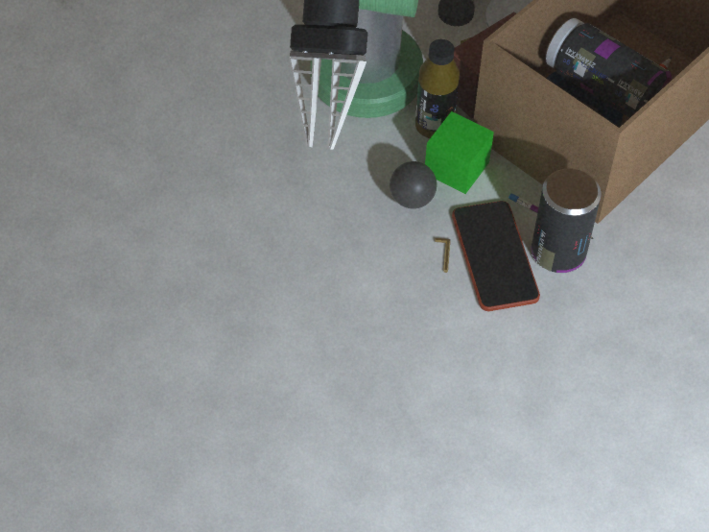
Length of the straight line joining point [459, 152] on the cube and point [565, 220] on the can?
0.18 m.
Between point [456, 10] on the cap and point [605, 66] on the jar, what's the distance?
0.27 m.
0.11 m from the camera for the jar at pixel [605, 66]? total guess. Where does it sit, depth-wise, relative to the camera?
1.92 m.
